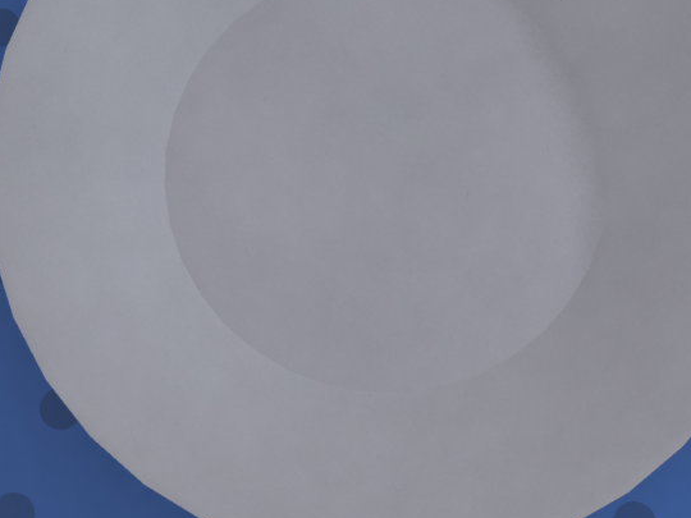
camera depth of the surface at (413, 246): 0.43 meters
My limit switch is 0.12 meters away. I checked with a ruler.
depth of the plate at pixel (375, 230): 0.43 meters
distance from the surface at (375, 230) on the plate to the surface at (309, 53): 0.05 meters
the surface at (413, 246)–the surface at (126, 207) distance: 0.08 meters
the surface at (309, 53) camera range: 0.44 meters
